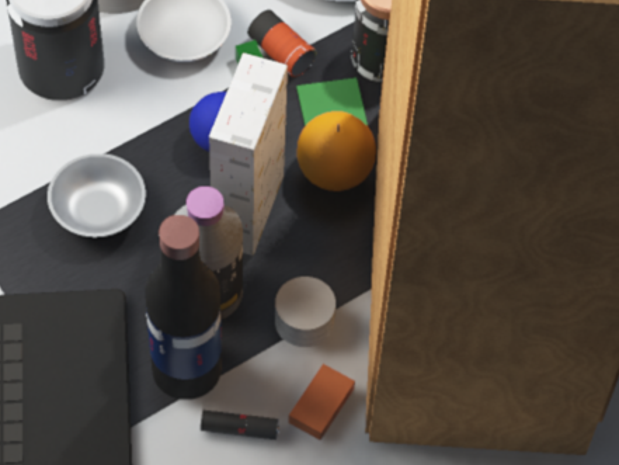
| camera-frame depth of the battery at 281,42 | 72 in |
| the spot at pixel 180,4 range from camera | 74 in |
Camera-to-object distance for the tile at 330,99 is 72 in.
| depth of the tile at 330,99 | 72 in |
